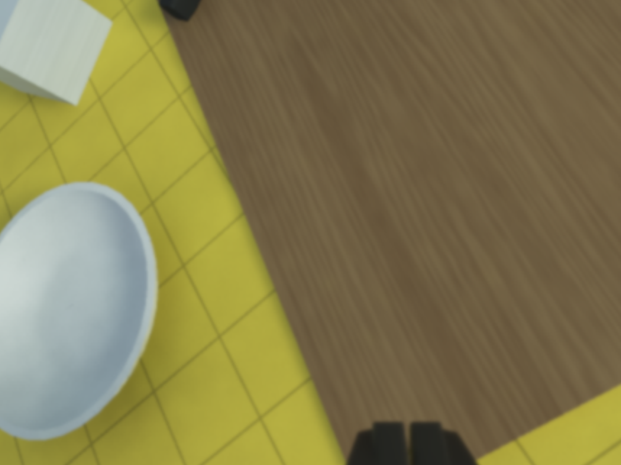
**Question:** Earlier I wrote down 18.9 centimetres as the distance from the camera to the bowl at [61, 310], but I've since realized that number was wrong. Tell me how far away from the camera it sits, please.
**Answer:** 25.1 centimetres

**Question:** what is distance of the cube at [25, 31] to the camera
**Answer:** 25.7 centimetres

